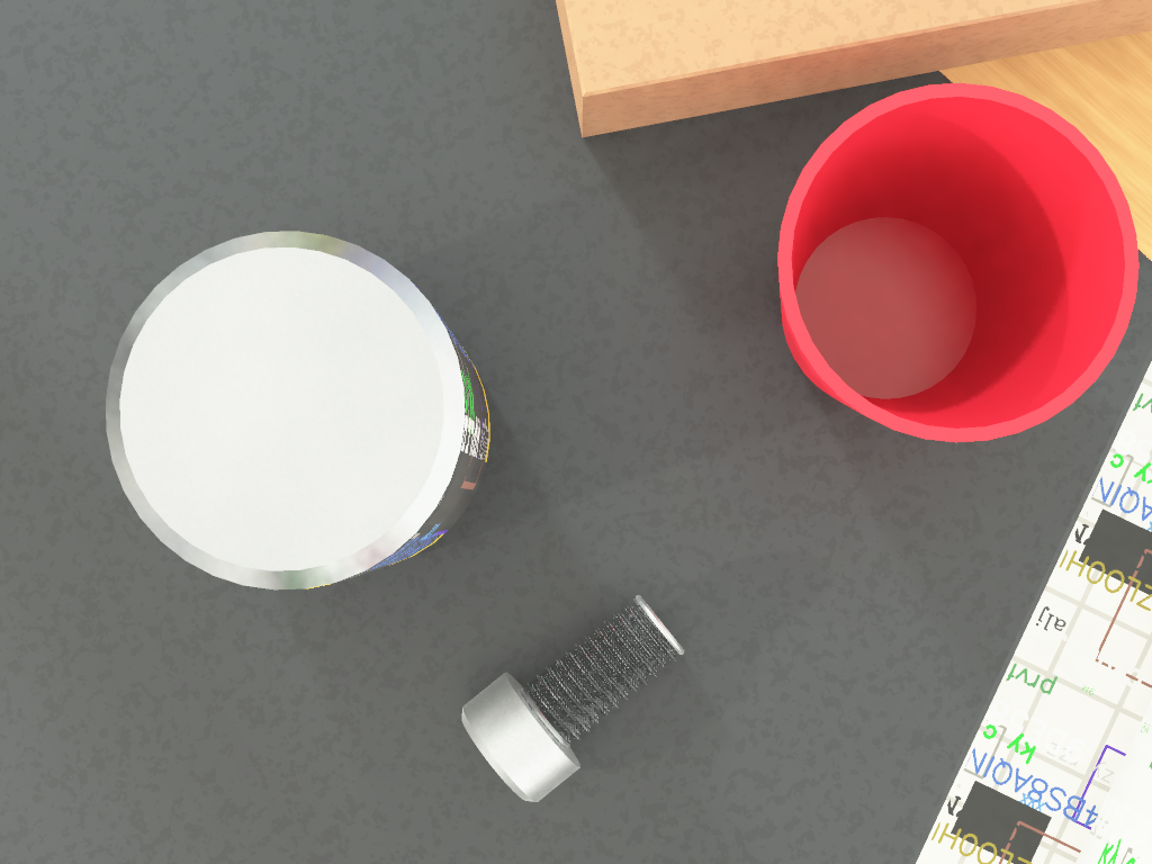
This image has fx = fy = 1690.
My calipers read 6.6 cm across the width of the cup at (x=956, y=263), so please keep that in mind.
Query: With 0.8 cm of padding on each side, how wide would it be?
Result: It works out to 8.2 cm.
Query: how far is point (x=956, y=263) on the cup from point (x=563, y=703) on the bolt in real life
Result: A straight line from point (x=563, y=703) on the bolt to point (x=956, y=263) on the cup would be 13.3 cm long.
